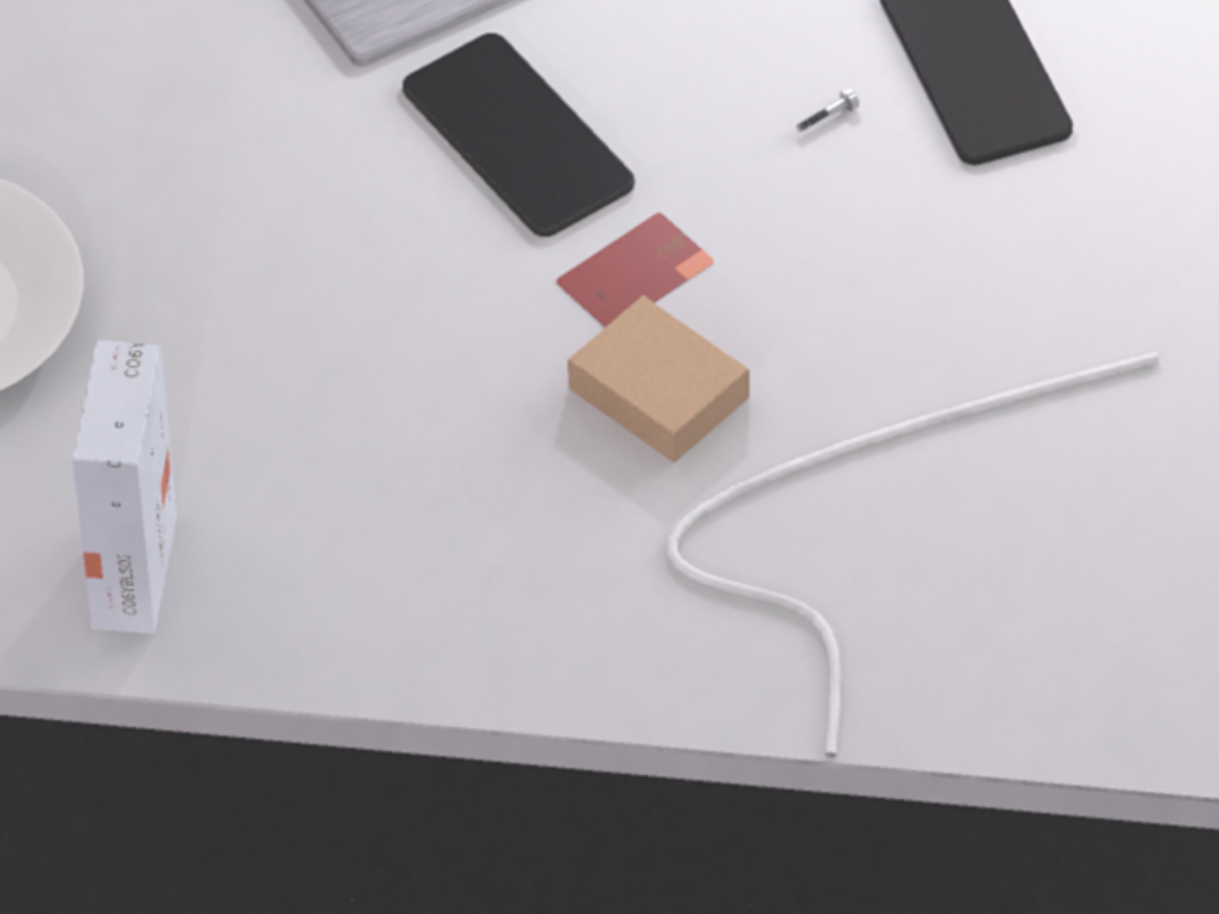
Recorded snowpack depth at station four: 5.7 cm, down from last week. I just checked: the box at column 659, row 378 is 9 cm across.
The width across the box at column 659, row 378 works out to 9 cm.
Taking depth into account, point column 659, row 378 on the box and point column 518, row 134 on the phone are 22 cm apart.
